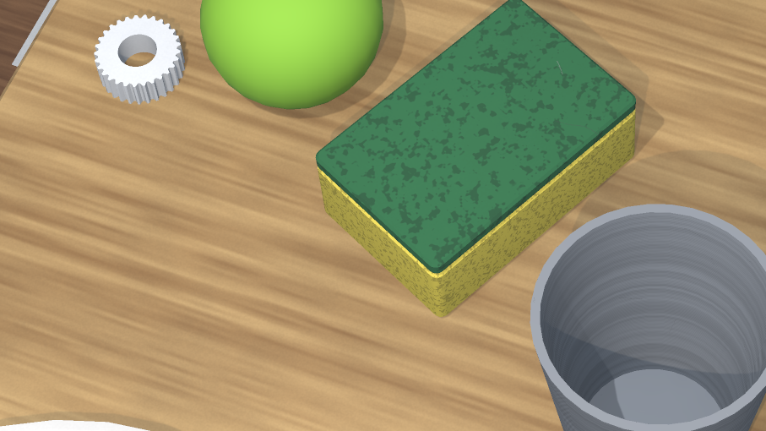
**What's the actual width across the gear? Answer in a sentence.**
My estimate is 3.1 cm.

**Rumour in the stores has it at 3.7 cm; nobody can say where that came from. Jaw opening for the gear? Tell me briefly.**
Looks like 3.1 cm.

